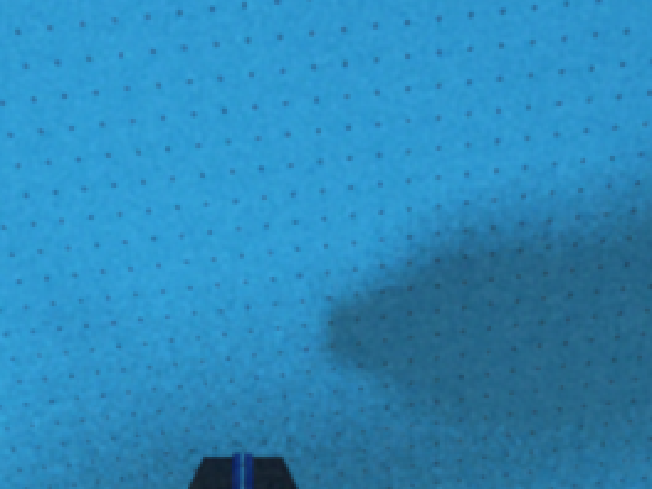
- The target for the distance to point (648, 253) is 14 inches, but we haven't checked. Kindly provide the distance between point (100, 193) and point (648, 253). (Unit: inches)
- ~6.5 inches
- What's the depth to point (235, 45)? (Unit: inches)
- ~7.4 inches
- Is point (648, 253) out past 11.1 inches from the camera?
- No
